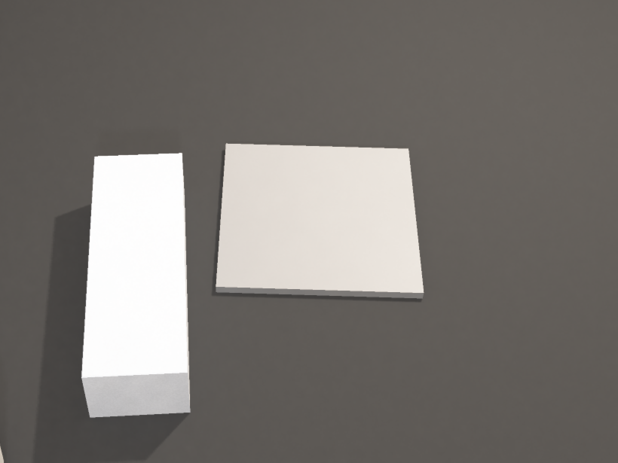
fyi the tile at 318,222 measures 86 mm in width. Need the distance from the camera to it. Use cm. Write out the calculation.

Actual size = 8.6 cm (from the question)
Edge pixels: (221, 218), (416, 223)
Apparent size = √((416 − 221)² + (223 − 218)²) = 195 px
Focal length ≈ 1000 px
Distance from the camera = focal length × actual size / apparent size = 1000 × 8.6 / 195 = 44.1 cm
